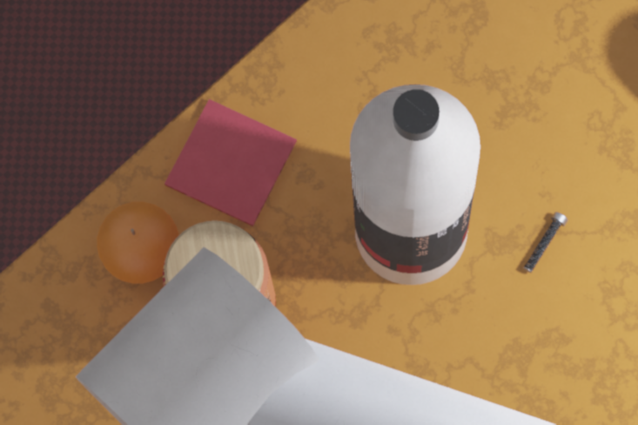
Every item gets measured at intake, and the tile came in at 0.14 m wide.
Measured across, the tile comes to 0.14 m.
